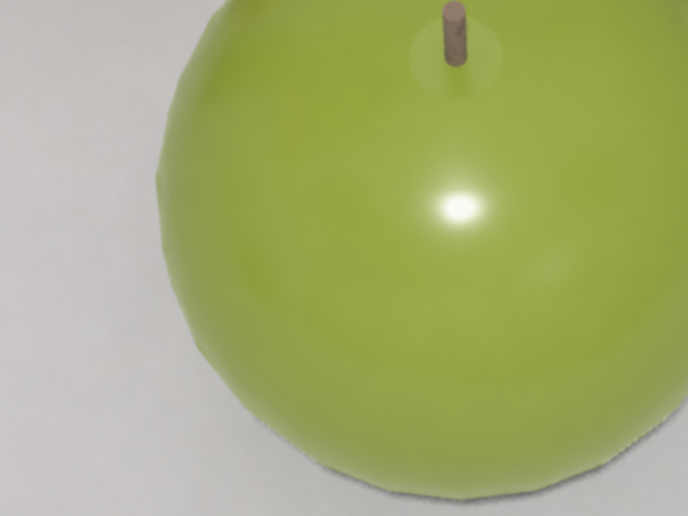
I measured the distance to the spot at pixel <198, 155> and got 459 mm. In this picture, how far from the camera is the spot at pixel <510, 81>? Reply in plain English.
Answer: The depth is 443 mm.
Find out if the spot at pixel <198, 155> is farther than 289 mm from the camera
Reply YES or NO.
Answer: YES
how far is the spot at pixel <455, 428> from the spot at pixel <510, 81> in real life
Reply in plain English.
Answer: I get 50 mm.
